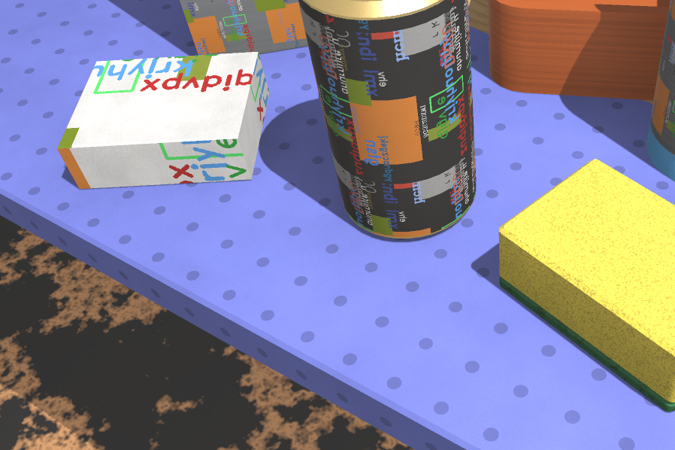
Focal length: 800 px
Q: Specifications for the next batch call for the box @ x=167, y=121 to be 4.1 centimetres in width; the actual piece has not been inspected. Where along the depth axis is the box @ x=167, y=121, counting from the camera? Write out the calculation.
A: Physical size ≈ 9.7 cm
Opposite edges: (67, 126), (264, 115)
Apparent size = √((264 - 67)² + (126 - 115)²) = 197 px
Depth = focal length · physical size / apparent size = 800 · 9.7 / 197 = 39.4 cm
